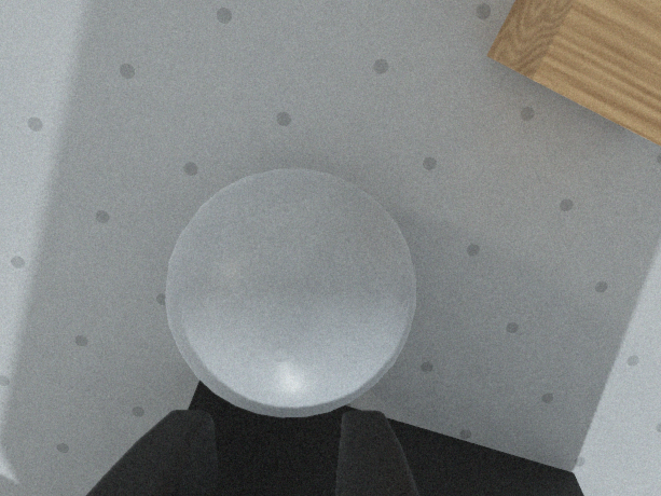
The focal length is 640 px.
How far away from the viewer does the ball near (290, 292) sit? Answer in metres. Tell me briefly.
About 0.132 metres from the camera.
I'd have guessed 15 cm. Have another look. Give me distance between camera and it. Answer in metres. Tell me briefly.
0.132 metres or so.
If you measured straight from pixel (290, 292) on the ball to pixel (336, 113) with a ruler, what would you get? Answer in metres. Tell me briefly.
Straight line: 0.065 metres.
